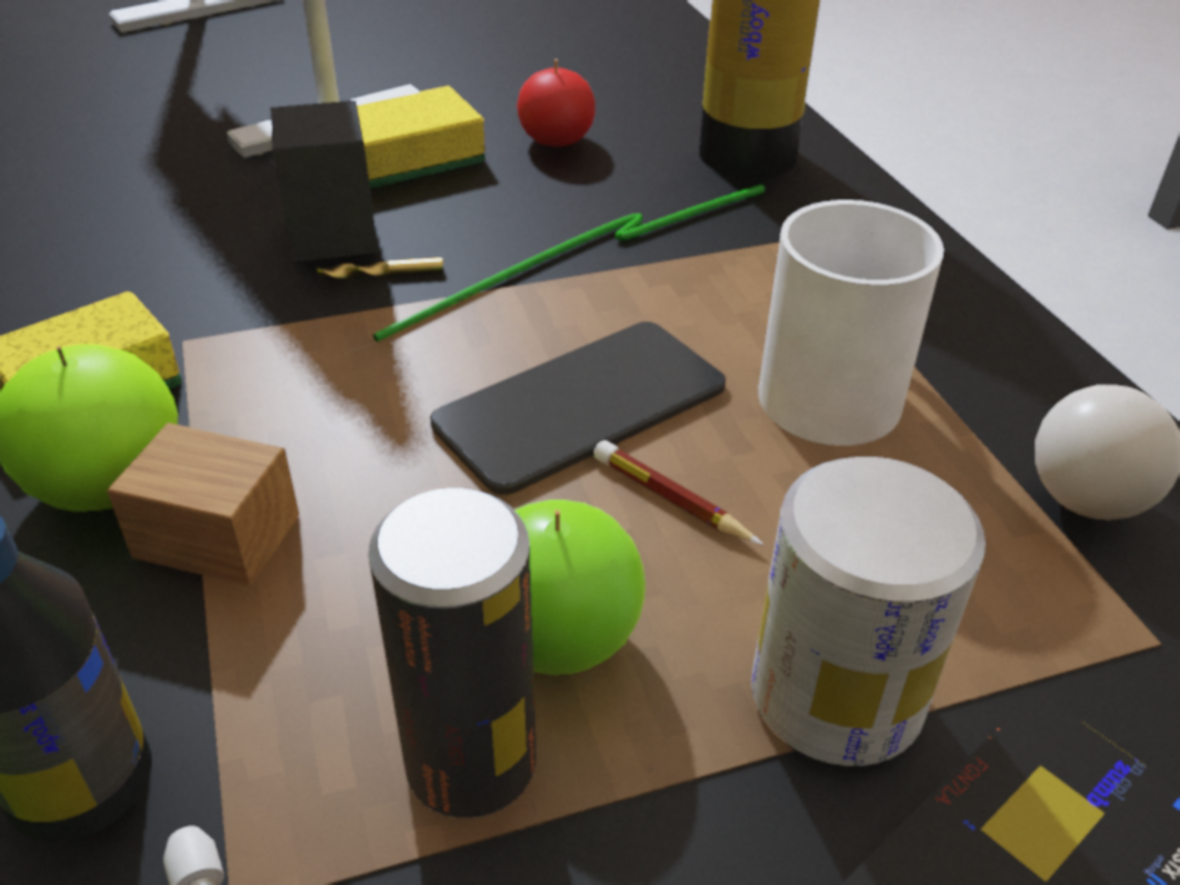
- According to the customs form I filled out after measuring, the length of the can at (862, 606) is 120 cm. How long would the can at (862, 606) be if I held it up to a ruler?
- That 120 cm doesn't fit this picture. I'd estimate 125 millimeters.
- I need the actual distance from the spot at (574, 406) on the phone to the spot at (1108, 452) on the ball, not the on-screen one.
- 270 millimeters
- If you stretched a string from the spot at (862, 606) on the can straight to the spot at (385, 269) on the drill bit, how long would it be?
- 440 millimeters
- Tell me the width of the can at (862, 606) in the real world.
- 71 millimeters
